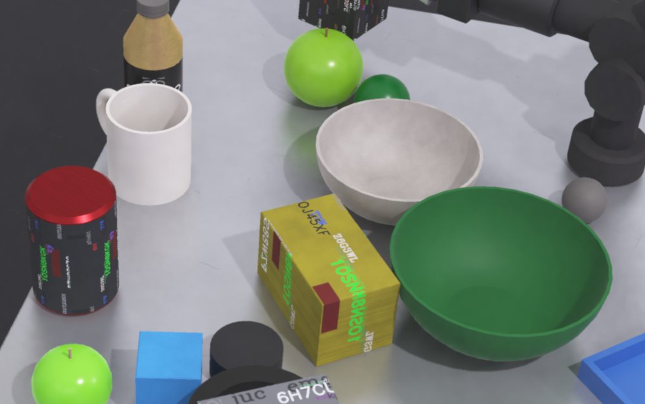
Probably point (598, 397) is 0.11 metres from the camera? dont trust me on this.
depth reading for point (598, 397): 1.155 metres
